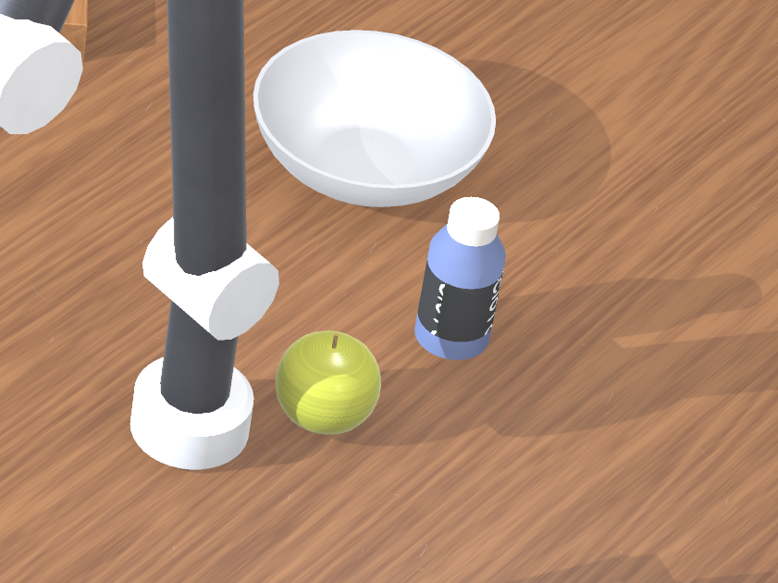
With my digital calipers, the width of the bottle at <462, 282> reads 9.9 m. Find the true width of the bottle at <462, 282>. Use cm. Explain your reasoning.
9.9 m can't be right, so I'll go by the picture.
Depth ≈ 260.2 cm
Endpoints: (424, 270), (500, 285)
Size in pixels = √((500 - 424)² + (285 - 270)²) = 77 px
Focal length ≈ 4340 px
Physical size = depth × size in pixels / focal length = 260.2 × 77 / 4340 = 4.6 cm
